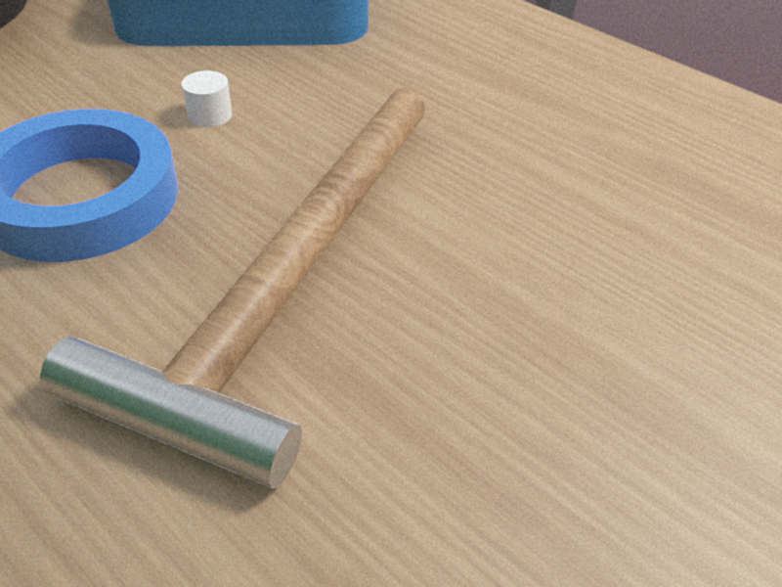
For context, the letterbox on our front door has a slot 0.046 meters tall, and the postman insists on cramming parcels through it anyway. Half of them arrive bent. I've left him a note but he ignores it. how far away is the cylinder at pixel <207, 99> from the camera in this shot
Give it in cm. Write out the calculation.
True size ≈ 2.7 cm
Edge pixels: (185, 102), (229, 96)
Size in the image = sqrt((229 - 185)^2 + (102 - 96)^2) = 44 px
Focal length ≈ 740 px
Distance from the camera = focal length * true size / size in the image = 740 * 2.7 / 44 = 45.4 cm
